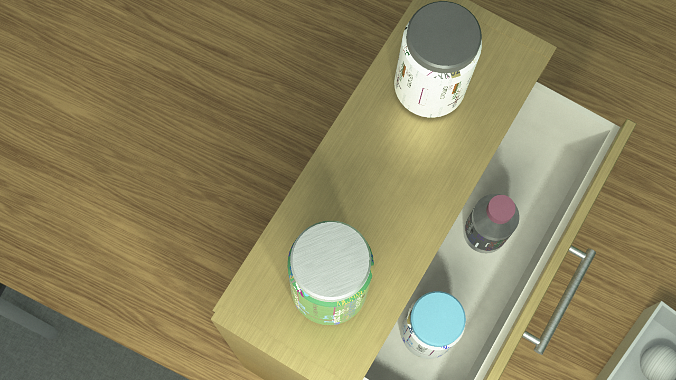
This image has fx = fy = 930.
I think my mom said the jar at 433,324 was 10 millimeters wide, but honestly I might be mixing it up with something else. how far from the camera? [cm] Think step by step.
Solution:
Real size ≈ 6.1 cm
Endpoints: (412, 304), (453, 345)
Apparent size = √((453 − 412)² + (345 − 304)²) = 58 px
Distance = focal length × real size / apparent size = 930 × 6.1 / 58 = 97.8 cm
